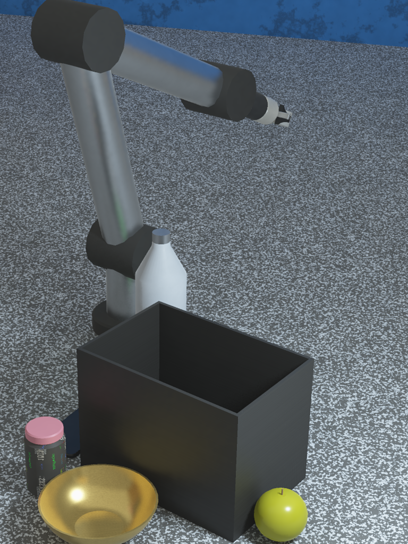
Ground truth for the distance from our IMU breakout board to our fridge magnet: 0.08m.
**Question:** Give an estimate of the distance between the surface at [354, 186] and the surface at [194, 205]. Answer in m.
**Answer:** About 0.44m, straight-line.

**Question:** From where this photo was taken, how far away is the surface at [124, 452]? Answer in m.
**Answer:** Close to 1.7m.

